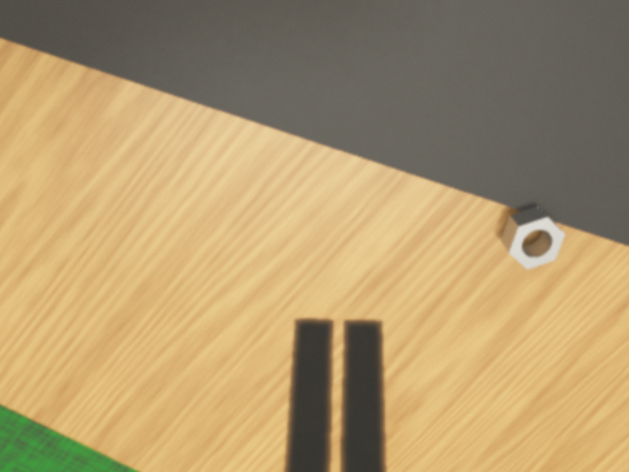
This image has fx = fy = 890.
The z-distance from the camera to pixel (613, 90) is 0.32 meters.
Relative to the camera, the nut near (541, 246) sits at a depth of 0.34 meters.
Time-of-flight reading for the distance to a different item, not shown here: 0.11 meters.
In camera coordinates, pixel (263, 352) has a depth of 0.35 meters.
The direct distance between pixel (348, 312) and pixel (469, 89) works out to 0.1 meters.
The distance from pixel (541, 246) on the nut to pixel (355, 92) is 0.1 meters.
